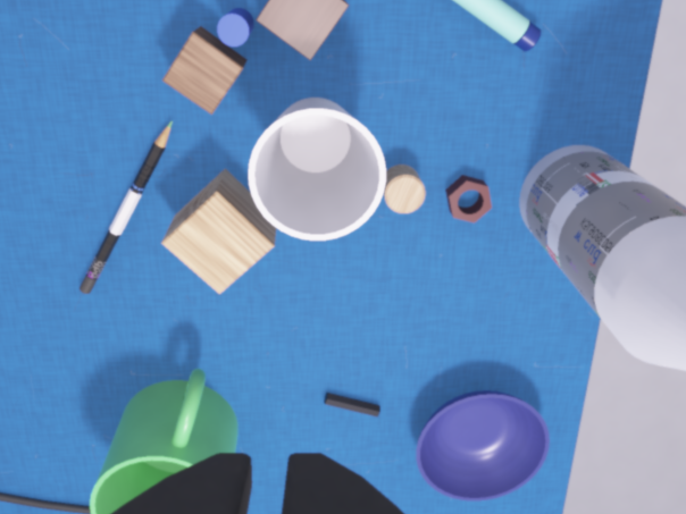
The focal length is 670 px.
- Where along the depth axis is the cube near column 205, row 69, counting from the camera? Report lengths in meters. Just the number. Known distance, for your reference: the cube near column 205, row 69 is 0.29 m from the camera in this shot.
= 0.29
